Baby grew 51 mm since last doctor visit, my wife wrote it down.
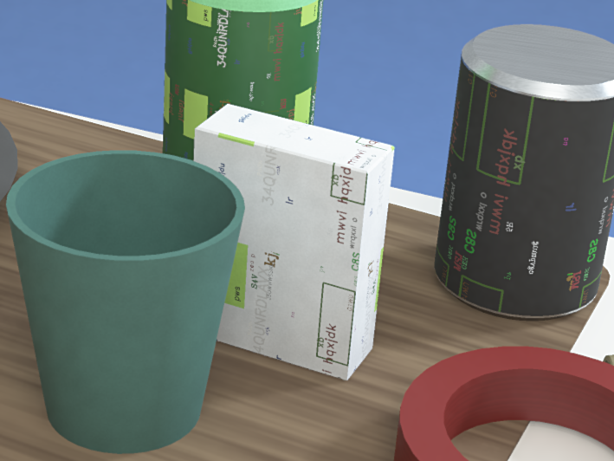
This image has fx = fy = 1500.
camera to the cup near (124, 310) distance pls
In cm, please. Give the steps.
Real size ~ 7.1 cm
Endpoints: (29, 319), (228, 280)
Size in the image = sqrt((228 - 29)**2 + (319 - 280)**2) = 203 px
Distance = focal length * real size / size in the image = 1500 * 7.1 / 203 = 52.5 cm
